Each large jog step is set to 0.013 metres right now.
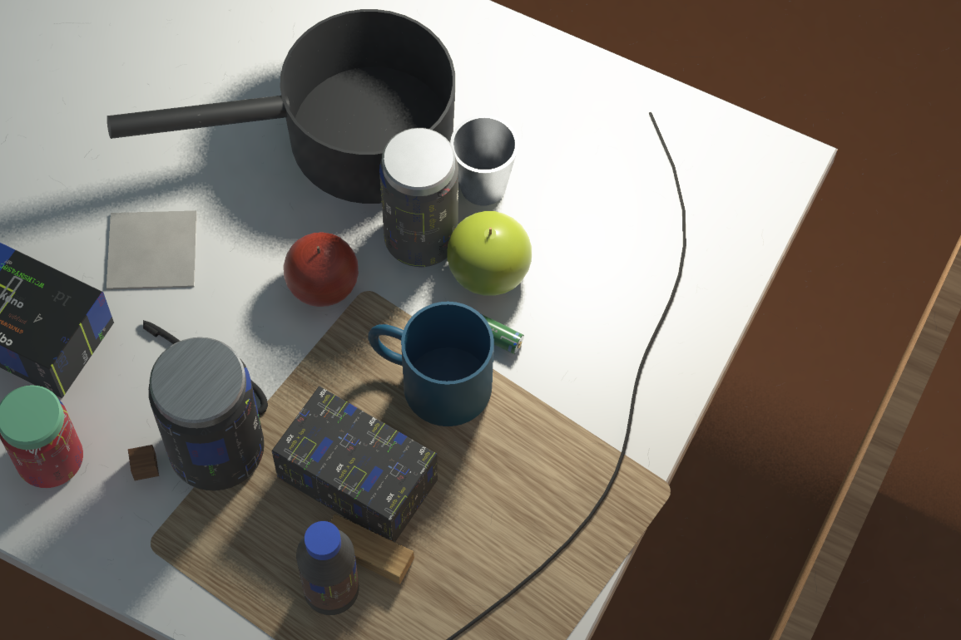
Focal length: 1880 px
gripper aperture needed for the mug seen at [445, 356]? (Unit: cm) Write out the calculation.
Distance from the camera: about 172.0 cm
Opposite edges: (403, 385), (491, 330)
Span in the image = sqrt((491 - 403)^2 + (385 - 330)^2) = 104 px
True span = distance from the camera * span in the image / focal length = 172.0 * 104 / 1880 = 9.5 cm
